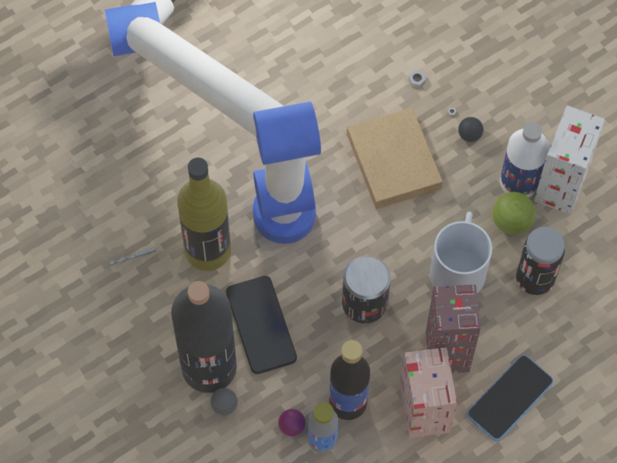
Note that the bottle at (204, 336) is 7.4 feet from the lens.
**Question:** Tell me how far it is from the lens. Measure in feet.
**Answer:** 7.4

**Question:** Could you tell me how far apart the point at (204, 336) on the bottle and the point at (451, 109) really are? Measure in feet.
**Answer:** 2

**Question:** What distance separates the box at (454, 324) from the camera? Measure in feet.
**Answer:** 7.6

